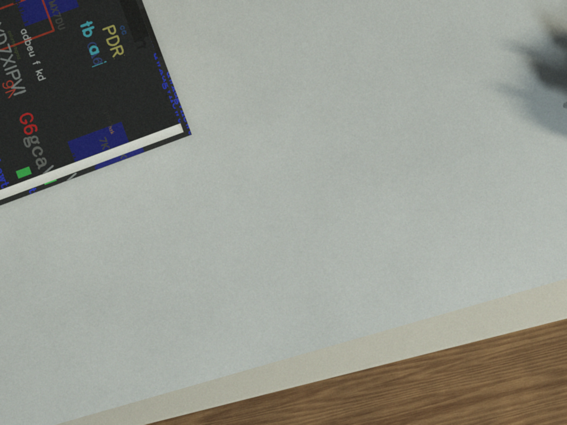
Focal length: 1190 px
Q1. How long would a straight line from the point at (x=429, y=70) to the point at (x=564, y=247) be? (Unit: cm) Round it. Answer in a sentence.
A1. That's roughly 7 centimeters.

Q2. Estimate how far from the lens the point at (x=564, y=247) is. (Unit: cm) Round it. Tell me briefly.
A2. Somewhere near 35 centimeters.

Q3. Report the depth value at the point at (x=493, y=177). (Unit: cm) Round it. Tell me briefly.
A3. Roughly 35 centimeters from the viewpoint.

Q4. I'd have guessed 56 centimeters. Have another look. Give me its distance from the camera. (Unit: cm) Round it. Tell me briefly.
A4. 35 centimeters from the camera.

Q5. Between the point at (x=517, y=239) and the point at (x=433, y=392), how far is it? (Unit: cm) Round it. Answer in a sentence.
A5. I'd say 145 centimeters.

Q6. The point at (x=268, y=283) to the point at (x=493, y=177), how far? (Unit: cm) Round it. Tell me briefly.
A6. About 7 centimeters, straight-line.

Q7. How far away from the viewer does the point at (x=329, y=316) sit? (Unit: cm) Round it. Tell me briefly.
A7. 35 centimeters.

